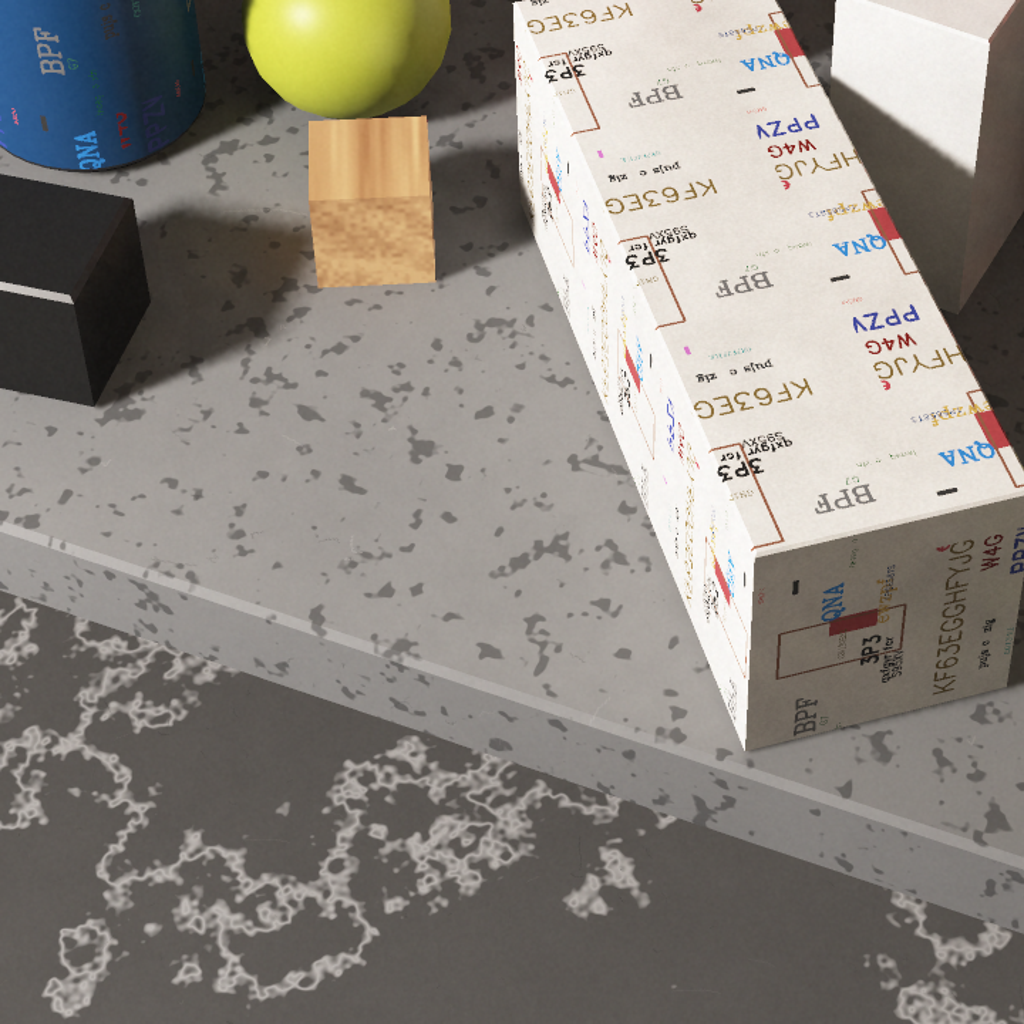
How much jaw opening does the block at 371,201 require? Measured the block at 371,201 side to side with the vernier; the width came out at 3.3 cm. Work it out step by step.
True size = 3.3 cm (from the question)
No estimate is needed, so the answer is 3.3 cm.
